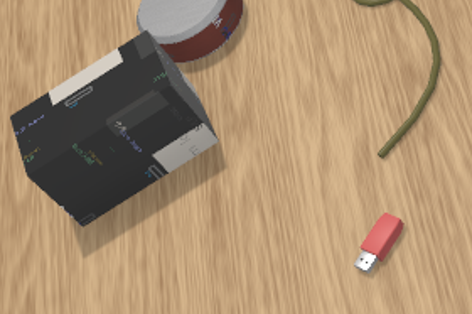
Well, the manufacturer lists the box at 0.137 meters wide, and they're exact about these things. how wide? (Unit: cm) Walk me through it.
Physical size = 13.7 cm, as given
So the width is 13.7 cm.
